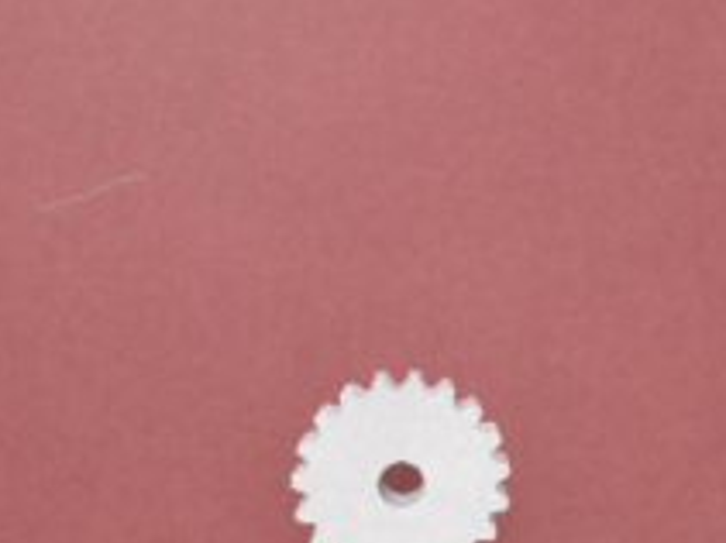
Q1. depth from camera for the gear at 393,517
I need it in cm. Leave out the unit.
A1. 18

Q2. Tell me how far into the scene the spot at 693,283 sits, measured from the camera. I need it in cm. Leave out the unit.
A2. 18

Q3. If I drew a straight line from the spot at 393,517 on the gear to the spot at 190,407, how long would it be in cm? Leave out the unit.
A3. 4

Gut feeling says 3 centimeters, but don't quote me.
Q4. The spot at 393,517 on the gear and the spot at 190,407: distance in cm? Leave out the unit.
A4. 4

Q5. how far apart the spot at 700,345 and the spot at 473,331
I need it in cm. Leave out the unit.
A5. 5

